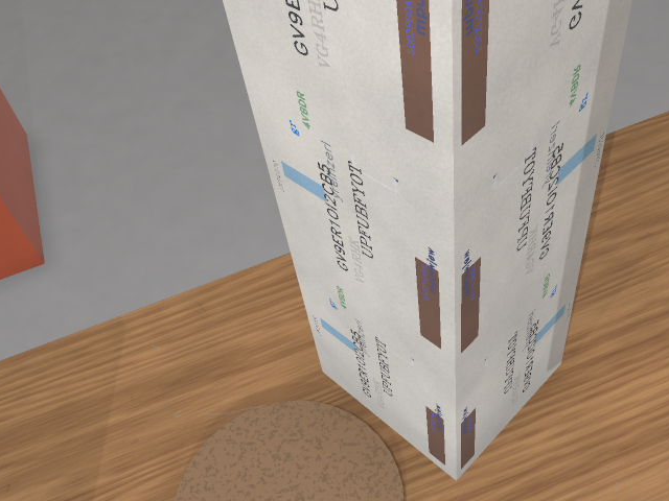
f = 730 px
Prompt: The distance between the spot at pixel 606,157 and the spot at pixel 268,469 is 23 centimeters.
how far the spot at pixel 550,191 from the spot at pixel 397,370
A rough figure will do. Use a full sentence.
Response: As the crow flies, the spot at pixel 550,191 to the spot at pixel 397,370 is 8 centimeters.

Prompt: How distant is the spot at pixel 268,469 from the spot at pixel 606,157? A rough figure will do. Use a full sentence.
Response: The vector from the spot at pixel 606,157 to the spot at pixel 268,469 has a length of 23 centimeters.

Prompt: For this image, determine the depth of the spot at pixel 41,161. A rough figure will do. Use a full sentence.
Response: The z-distance from the camera to the spot at pixel 41,161 is 165 centimeters.

